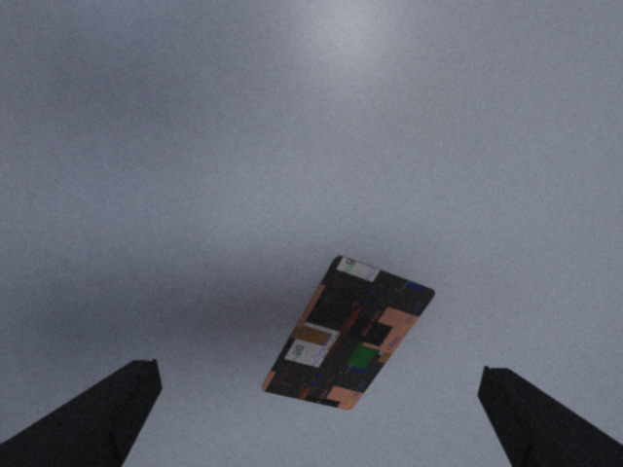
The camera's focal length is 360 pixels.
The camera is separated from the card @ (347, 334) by 17.4 cm.
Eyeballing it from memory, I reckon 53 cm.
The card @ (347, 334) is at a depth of 17.4 cm.
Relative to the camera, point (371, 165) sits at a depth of 13.8 cm.
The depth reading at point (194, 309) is 15.8 cm.
